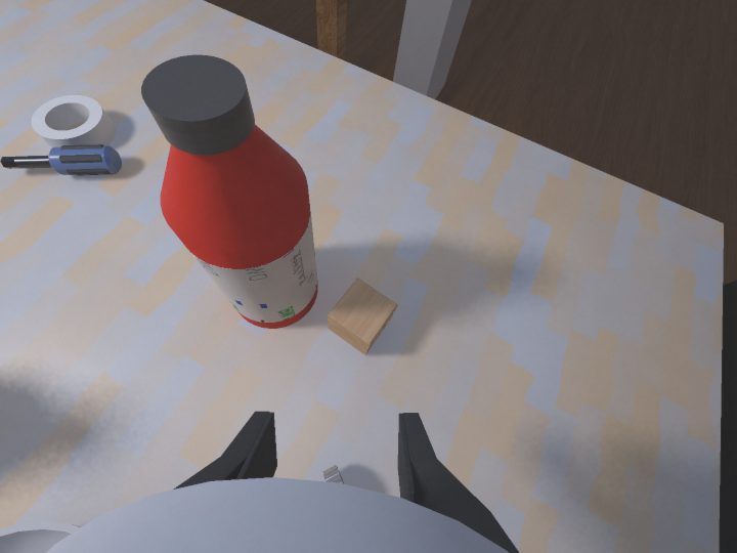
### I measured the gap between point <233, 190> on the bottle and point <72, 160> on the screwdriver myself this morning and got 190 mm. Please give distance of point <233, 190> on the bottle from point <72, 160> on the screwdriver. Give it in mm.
190 mm

